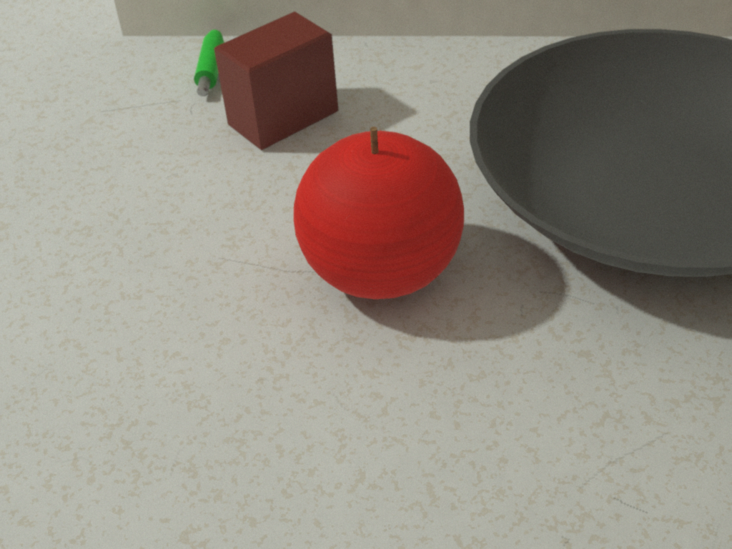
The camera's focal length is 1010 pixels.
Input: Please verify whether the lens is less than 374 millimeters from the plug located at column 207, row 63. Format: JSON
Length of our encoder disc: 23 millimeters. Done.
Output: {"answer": false}
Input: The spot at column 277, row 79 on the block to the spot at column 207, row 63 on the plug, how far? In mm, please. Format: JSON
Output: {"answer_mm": 68}
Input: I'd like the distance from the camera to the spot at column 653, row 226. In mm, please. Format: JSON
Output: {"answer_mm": 402}
